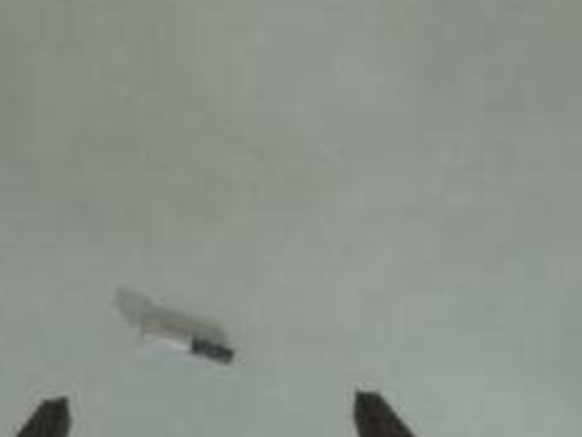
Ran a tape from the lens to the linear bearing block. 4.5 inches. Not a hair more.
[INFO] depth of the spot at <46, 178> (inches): 8.9
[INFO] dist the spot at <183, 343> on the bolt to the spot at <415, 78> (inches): 5.6
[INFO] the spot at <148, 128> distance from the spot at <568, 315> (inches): 8
